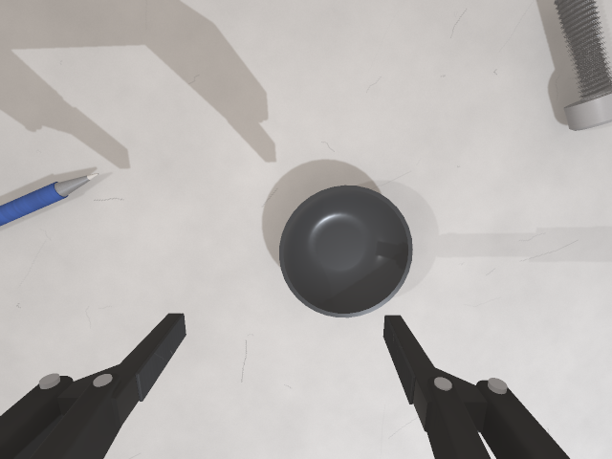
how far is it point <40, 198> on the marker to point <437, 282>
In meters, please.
0.29 m

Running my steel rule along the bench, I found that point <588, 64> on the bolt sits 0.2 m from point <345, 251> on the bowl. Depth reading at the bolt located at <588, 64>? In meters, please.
0.21 m

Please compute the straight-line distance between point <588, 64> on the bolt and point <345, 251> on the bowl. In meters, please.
0.2 m

